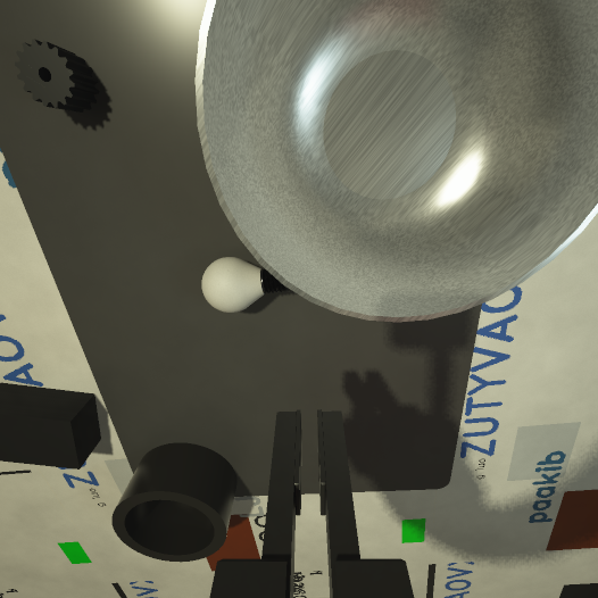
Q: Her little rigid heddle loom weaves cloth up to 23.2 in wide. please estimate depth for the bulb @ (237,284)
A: around 7.9 in
